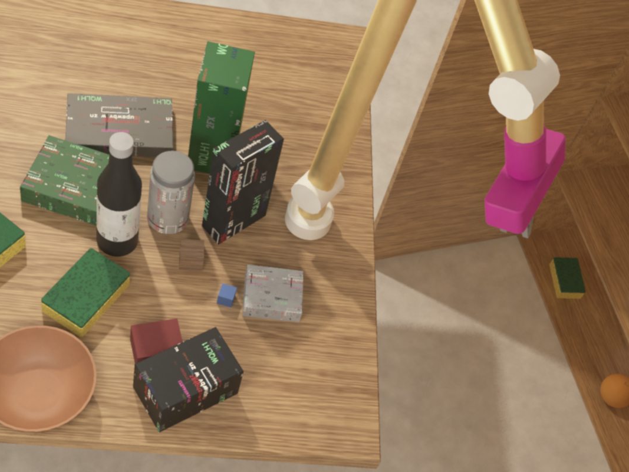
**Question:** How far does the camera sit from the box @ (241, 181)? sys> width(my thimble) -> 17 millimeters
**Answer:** 1487 millimeters.

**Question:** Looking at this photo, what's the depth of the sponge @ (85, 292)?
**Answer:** 1475 millimeters.

